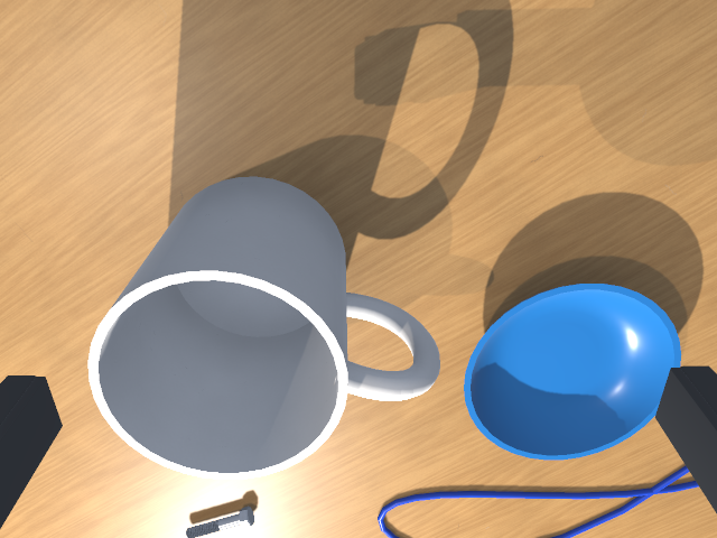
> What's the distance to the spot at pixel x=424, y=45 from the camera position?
That's 21.4 cm.
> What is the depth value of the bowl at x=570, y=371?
That's 27.7 cm.
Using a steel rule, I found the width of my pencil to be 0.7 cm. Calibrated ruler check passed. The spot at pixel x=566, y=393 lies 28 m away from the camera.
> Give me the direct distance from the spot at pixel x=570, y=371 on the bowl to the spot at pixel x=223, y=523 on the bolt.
About 19.8 cm, straight-line.
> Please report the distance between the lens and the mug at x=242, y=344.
Its depth is about 25.6 cm.
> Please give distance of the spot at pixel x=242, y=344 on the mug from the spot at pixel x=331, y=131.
Estimated: 10.1 cm.
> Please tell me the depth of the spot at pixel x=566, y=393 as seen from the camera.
It looks closer to 28.3 cm, so I'd double-check that 28 m.
